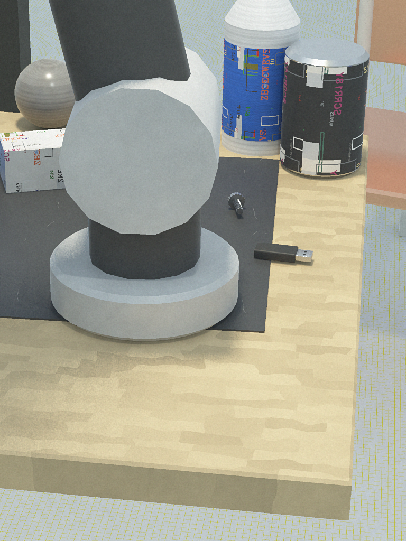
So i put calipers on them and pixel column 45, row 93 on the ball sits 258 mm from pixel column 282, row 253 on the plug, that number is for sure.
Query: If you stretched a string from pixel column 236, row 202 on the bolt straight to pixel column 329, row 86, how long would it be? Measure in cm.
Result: 10.3
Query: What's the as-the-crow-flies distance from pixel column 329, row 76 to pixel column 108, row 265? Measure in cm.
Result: 24.5
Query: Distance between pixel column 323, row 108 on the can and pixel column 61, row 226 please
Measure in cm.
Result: 19.5
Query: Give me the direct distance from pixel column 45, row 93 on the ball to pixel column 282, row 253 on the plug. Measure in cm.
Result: 25.8
